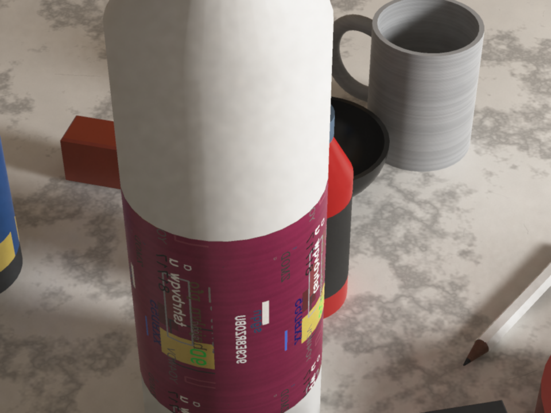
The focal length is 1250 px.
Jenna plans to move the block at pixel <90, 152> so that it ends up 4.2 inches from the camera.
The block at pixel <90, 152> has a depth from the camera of 29.3 inches.
